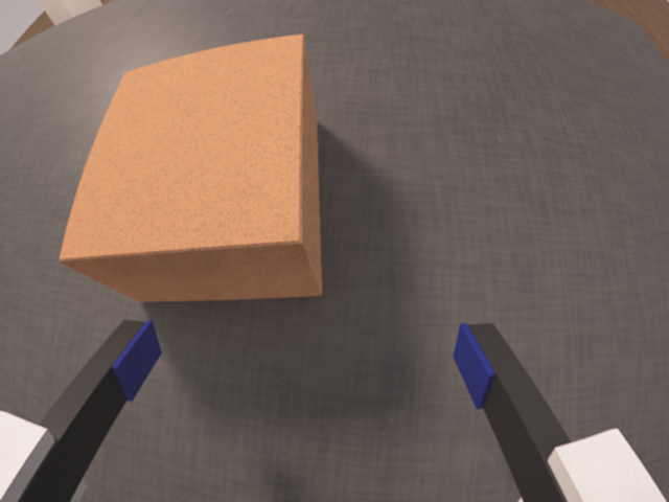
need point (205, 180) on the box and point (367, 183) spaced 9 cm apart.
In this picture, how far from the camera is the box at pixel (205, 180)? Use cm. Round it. The camera sees the box at pixel (205, 180) at a depth of 12 cm.
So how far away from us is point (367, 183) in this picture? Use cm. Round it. The distance between the lens and point (367, 183) is 19 cm.
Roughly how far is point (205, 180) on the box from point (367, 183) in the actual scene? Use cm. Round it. In the real scene, point (205, 180) on the box and point (367, 183) are separated by 10 cm, point to point.
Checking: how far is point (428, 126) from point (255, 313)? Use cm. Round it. As the crow flies, point (428, 126) to point (255, 313) is 15 cm.
